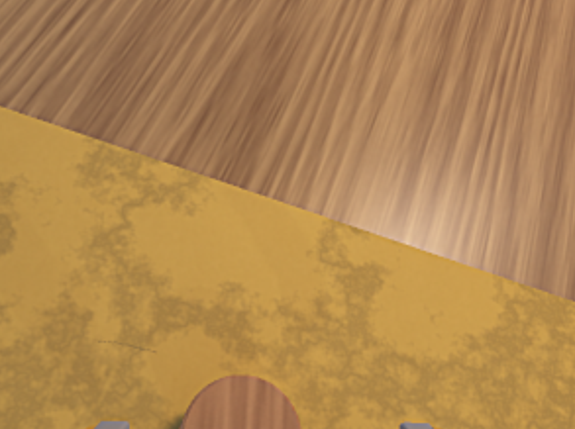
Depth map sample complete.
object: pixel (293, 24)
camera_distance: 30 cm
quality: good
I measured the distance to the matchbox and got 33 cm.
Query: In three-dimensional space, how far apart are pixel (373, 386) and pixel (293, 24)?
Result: ~20 cm
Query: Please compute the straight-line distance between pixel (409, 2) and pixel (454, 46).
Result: ~4 cm
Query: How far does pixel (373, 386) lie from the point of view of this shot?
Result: ~20 cm
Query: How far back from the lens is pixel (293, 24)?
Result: 30 cm
